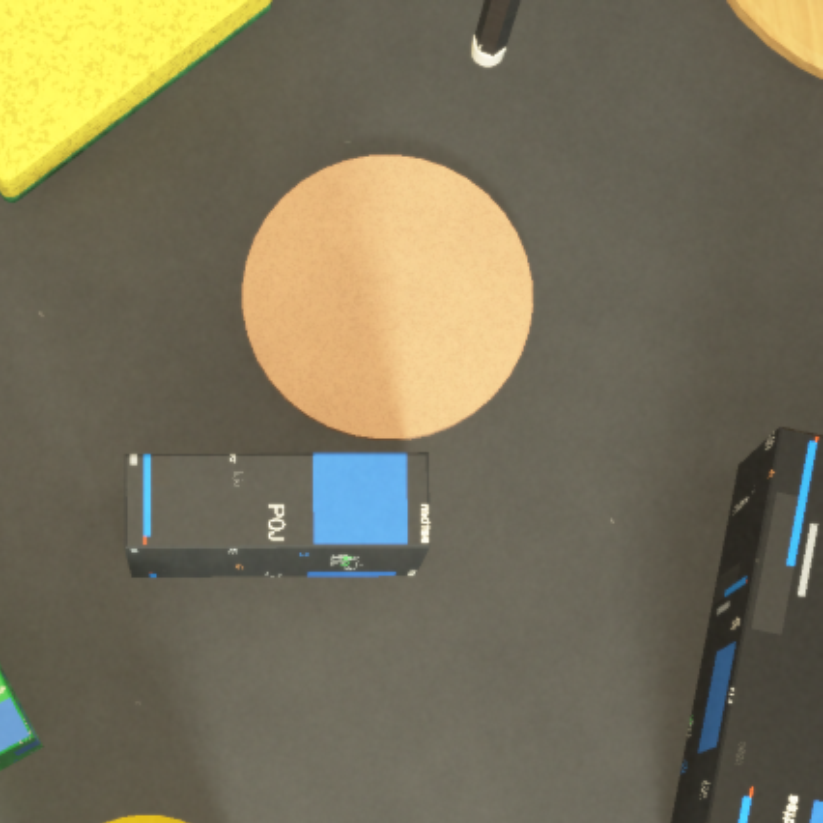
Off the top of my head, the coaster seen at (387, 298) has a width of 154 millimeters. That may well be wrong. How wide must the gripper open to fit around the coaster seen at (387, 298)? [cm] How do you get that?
Depth ≈ 92.8 cm
Endpoints: (250, 252), (525, 343)
Size in the image = √((525 - 250)² + (343 - 252)²) = 290 px
Focal length ≈ 2940 px
Real size = depth × size in the image / focal length = 92.8 × 290 / 2940 = 9.2 cm
